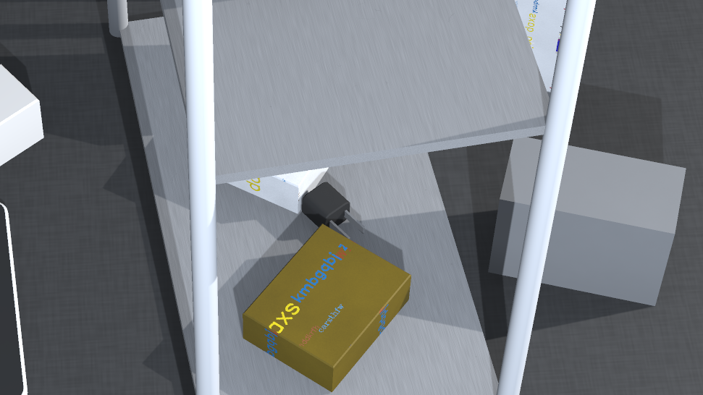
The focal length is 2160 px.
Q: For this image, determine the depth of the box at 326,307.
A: 1.31m
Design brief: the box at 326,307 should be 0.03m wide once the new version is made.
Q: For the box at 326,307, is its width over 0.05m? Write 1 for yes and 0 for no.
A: 1
